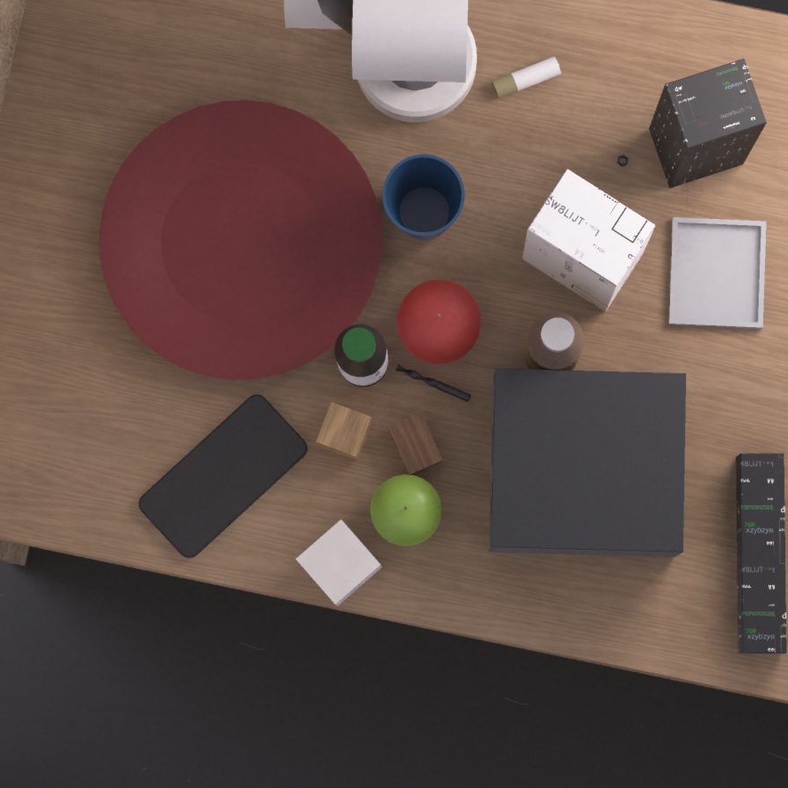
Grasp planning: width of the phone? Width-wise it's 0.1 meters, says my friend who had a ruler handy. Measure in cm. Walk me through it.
Real size ~ 10.0 cm (your figure)
There's nothing to calculate: the width is 10.0 cm.
